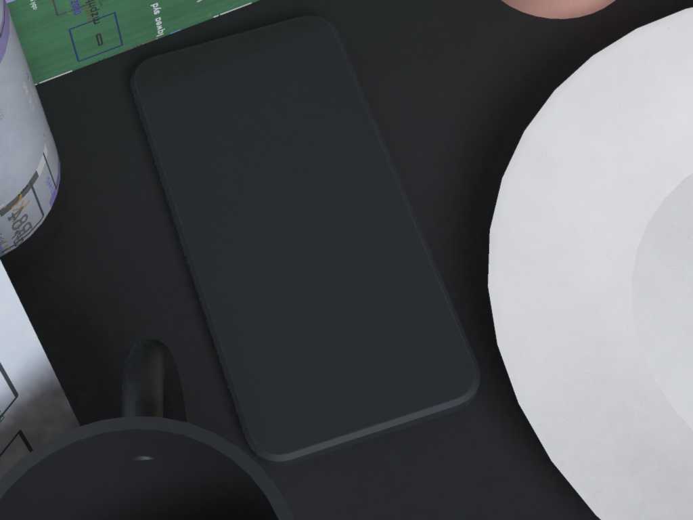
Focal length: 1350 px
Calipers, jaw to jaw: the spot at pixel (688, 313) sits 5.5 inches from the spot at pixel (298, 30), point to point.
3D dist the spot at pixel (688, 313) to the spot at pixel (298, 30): 5.5 inches.
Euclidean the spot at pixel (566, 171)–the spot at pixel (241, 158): 3.6 inches.
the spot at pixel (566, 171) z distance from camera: 14.6 inches.
